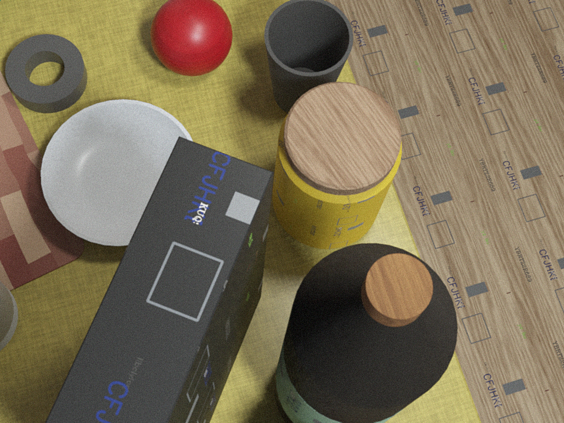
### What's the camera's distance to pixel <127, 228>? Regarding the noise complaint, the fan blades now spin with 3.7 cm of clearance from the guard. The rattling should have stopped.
Close to 72.5 cm.

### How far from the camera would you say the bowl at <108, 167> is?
74.5 cm.

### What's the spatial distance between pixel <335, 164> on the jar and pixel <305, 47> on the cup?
About 17.7 cm.

